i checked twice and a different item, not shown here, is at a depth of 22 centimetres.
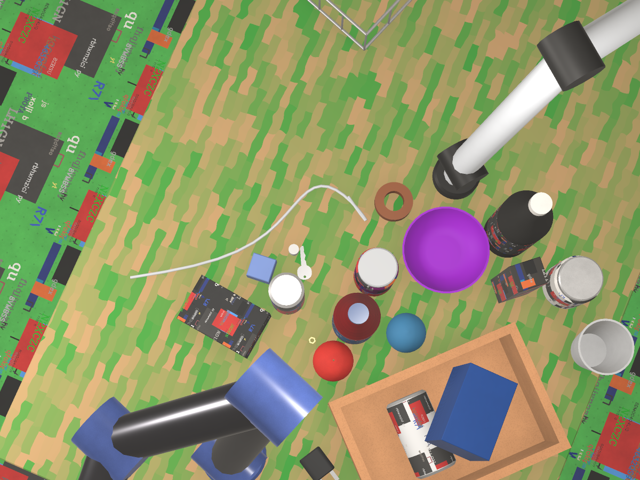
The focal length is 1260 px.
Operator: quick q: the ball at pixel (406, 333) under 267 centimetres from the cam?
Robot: Yes
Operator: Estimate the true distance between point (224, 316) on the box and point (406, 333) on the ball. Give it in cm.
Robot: 28 centimetres
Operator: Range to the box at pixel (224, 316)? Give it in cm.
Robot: 191 centimetres
